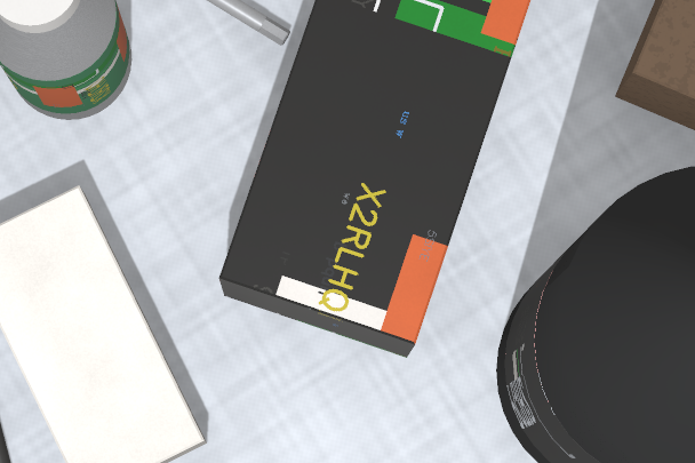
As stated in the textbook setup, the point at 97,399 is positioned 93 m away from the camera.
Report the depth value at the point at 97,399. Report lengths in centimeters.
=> 93 m can't be right. It looks like about 92.8 centimetres.
